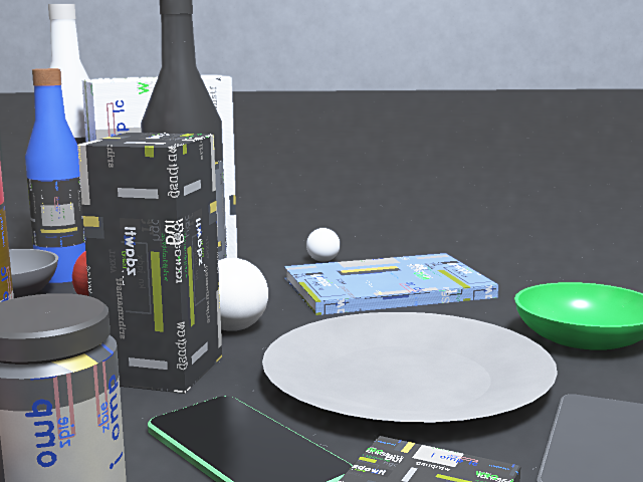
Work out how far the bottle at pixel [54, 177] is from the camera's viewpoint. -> 91.7 cm
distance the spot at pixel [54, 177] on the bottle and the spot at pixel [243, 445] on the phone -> 47.8 cm
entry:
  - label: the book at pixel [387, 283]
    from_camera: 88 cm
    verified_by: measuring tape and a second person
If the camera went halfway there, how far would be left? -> 44 cm
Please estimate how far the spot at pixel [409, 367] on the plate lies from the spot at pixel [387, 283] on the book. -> 20 cm
